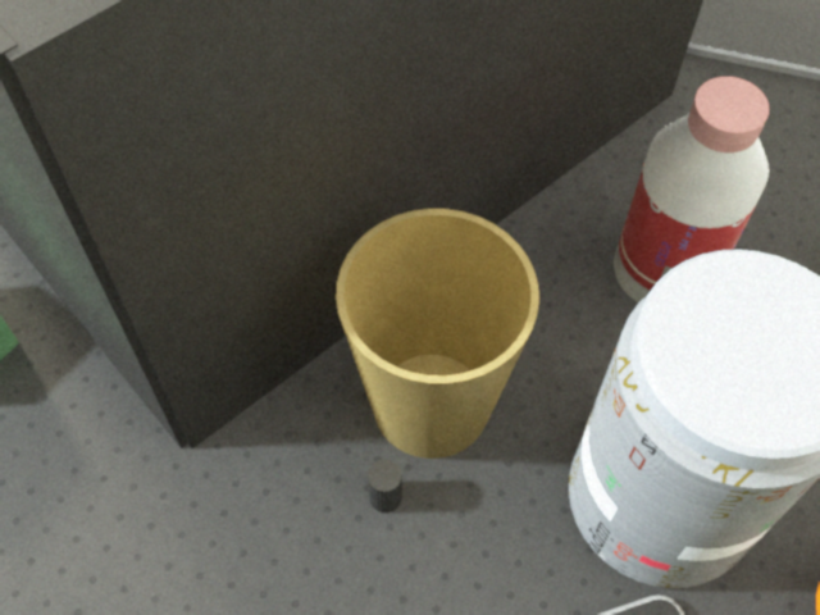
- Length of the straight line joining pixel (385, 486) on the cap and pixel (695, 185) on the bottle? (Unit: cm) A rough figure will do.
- 18 centimeters
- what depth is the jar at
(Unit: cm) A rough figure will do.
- 33 centimeters
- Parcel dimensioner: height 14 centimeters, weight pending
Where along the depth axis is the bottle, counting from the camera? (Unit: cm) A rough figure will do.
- 44 centimeters
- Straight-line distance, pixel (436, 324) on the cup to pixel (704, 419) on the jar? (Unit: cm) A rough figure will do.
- 18 centimeters
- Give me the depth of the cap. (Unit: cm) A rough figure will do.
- 45 centimeters
